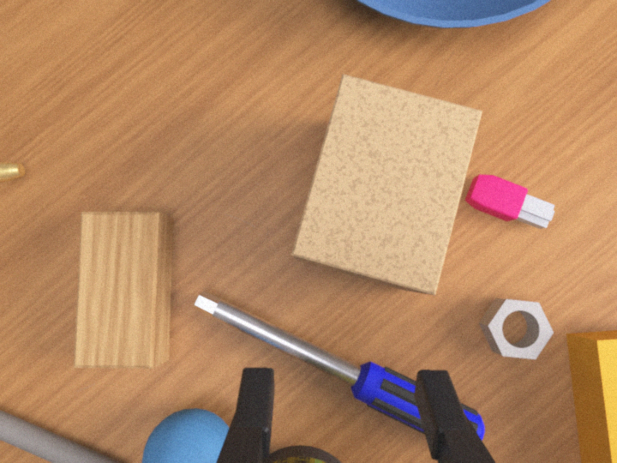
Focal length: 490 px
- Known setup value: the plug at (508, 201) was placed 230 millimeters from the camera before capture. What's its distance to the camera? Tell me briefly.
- That's given as 230 millimeters.
